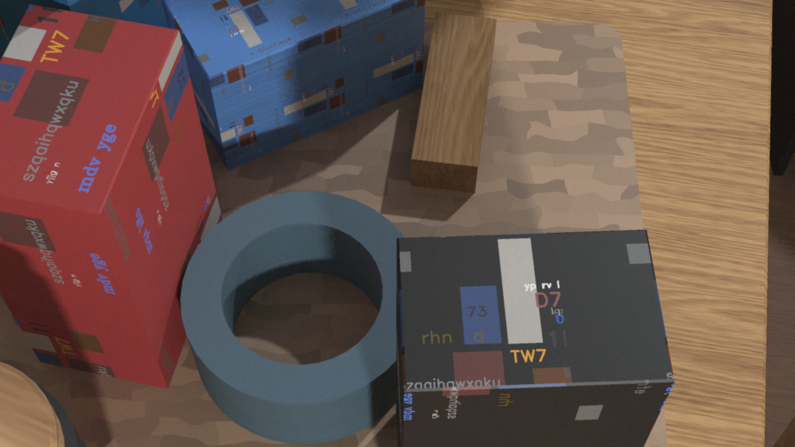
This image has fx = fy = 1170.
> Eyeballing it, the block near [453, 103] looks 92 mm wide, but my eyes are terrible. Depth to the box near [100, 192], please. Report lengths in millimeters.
447
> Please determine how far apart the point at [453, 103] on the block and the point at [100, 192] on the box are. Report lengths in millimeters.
247
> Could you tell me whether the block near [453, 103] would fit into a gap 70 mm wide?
yes
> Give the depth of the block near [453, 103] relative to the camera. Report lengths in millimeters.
641
